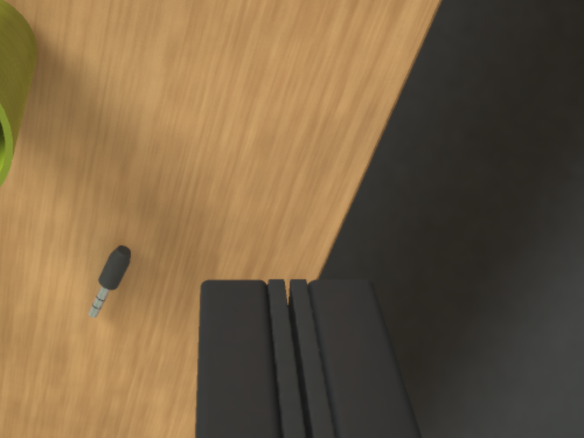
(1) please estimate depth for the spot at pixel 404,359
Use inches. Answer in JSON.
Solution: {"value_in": 31.7}
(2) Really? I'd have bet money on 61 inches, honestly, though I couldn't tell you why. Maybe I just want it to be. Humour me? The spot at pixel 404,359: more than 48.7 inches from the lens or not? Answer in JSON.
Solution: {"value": false}
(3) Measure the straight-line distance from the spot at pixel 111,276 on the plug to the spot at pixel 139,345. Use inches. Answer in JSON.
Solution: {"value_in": 2.9}
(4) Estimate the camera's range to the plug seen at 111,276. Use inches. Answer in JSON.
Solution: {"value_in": 15.4}
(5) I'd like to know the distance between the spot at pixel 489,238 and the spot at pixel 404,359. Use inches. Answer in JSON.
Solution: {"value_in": 7.8}
